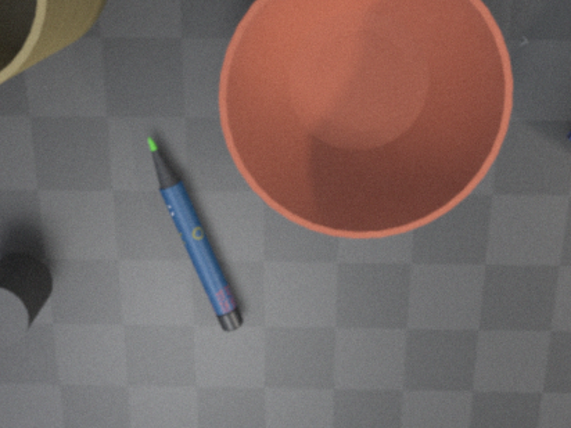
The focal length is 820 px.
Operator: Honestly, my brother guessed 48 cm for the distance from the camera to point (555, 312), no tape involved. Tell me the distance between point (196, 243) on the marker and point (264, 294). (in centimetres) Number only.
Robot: 5
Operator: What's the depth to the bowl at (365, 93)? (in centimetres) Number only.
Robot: 38
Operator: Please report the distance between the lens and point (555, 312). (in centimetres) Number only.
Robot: 42
